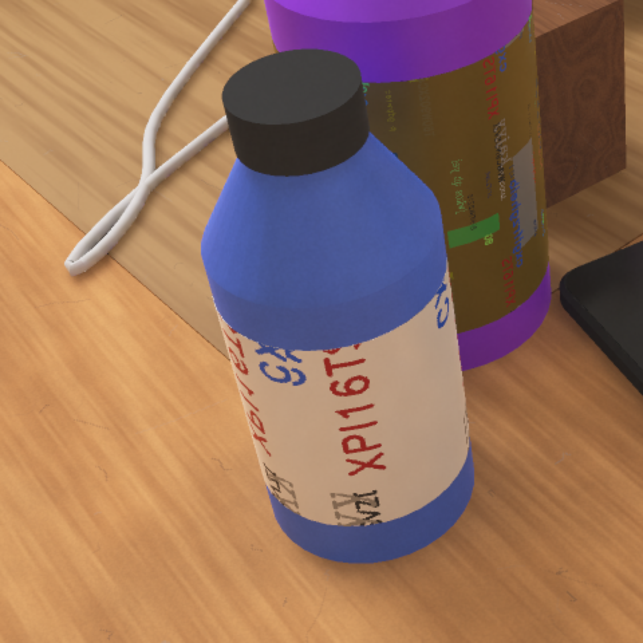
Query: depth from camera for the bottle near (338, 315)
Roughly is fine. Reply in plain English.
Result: The depth is 12 inches.
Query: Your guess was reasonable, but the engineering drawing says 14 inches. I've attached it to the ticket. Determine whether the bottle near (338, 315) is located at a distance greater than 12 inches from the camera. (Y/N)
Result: Y
